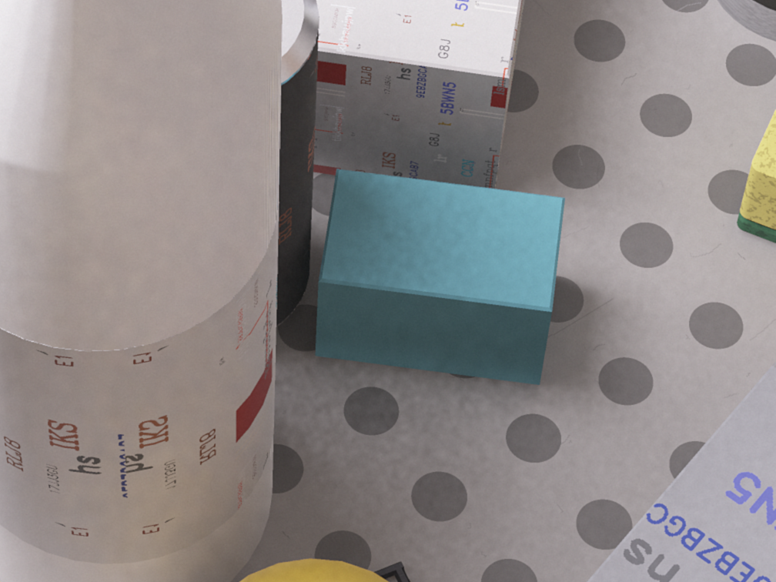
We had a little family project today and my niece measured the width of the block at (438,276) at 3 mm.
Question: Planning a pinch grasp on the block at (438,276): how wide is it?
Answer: I think there's been a mix-up: it looks like 66 mm, not 3 mm.

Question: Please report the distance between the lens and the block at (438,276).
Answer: 911 mm

